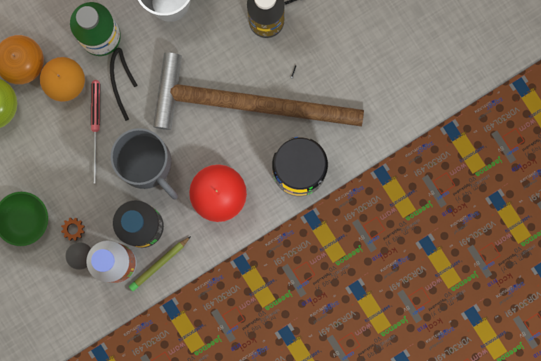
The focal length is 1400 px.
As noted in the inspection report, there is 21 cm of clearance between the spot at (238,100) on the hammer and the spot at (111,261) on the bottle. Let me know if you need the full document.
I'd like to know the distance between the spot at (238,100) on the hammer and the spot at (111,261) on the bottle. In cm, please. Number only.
21

